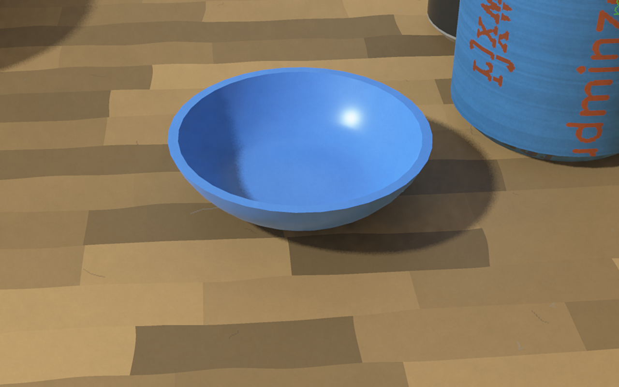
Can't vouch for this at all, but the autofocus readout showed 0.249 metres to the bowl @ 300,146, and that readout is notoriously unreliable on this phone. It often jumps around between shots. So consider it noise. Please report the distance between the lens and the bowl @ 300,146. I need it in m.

0.326

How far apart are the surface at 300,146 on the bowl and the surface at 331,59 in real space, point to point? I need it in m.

0.066

